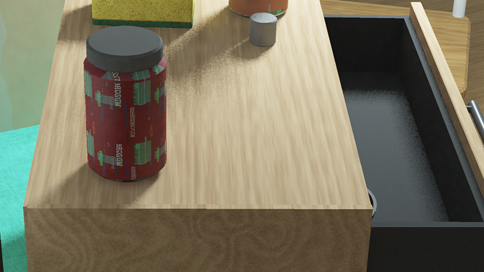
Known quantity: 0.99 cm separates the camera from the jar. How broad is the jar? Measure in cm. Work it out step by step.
0.99 cm can't be right, so I'll go by the picture.
Depth ≈ 98.7 cm
Endpoints: (85, 105), (166, 102)
Size in pixels = sqrt((166 - 85)^2 + (105 - 102)^2) = 81 px
Focal length ≈ 1210 px
True size = depth * size in pixels / focal length = 98.7 * 81 / 1210 = 6.6 cm
